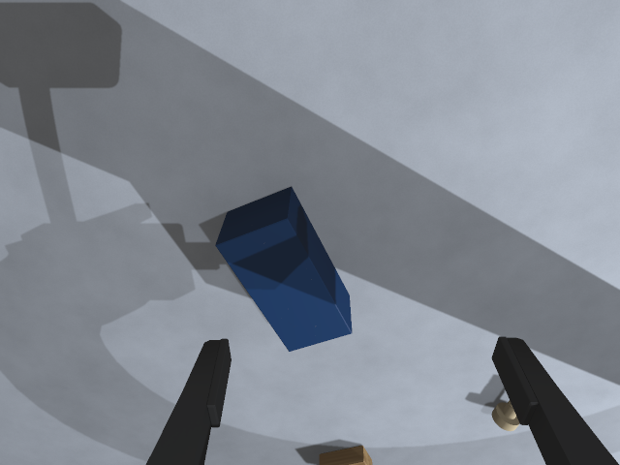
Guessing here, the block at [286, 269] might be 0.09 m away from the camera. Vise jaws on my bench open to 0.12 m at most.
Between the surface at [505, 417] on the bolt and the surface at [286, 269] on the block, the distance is 0.26 m.
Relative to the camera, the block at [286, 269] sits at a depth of 0.27 m.
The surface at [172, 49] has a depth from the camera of 0.24 m.
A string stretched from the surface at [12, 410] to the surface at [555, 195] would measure 0.51 m.
